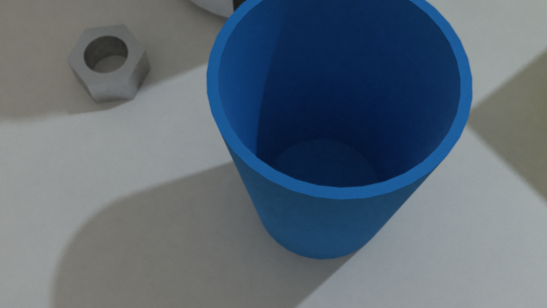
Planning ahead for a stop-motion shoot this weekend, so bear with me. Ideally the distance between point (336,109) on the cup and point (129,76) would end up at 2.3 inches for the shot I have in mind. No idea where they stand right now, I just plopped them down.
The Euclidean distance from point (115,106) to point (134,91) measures 0.4 inches.
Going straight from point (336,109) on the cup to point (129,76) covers 3.1 inches.
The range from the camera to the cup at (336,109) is 9.6 inches.
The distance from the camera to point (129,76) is 10.3 inches.
